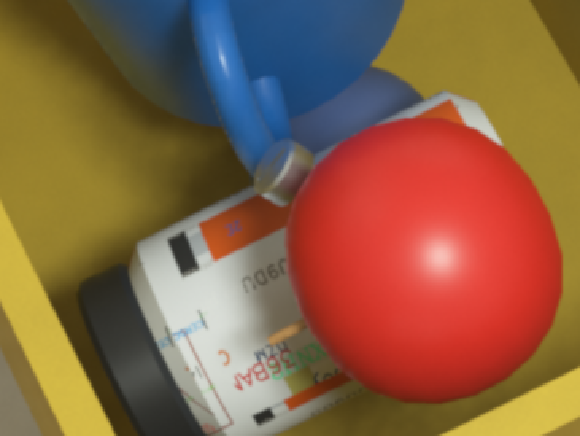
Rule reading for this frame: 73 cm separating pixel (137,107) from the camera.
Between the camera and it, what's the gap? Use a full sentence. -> The z-distance from the camera to pixel (137,107) is 73 cm.
